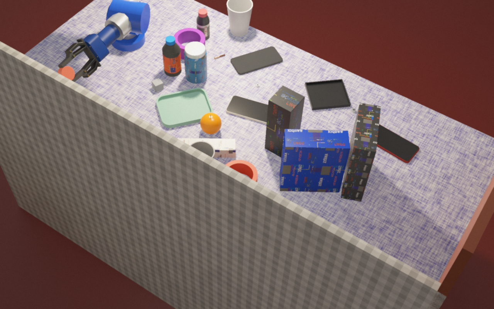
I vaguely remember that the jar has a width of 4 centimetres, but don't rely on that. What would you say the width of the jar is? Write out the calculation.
Distance from the camera ≈ 197.4 cm
Edge pixels: (184, 63), (206, 62)
Size in pixels = sqrt((206 - 184)^2 + (63 - 62)^2) = 22 px
Focal length ≈ 650 px
Physical size = distance from the camera * size in pixels / focal length = 197.4 * 22 / 650 = 6.7 cm
